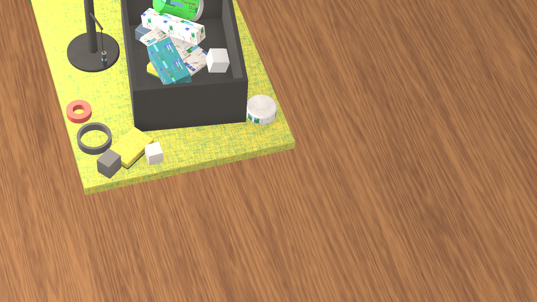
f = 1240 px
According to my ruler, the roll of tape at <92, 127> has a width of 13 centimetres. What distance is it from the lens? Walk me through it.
Physical size = 13.0 cm (from the question)
Edges: (76, 138), (111, 138)
Size in the image = 111 − 76 = 35 px
Distance from the camera = focal length × physical size ÷ size in the image = 1240 × 13.0 ÷ 35 = 460.6 cm
